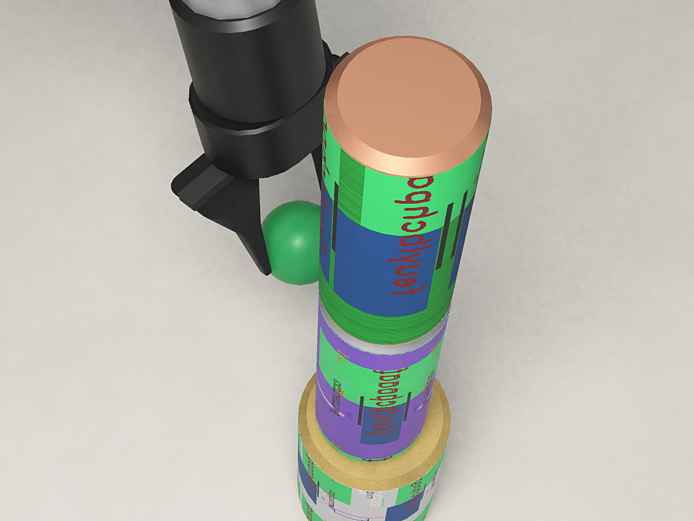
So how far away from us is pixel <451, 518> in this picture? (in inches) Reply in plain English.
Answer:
30 inches.
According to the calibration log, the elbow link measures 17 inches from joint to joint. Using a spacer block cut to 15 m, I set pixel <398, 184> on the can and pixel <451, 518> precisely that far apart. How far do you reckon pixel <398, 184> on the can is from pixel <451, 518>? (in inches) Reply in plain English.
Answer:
15 m can't be right. It looks like about 15 inches.
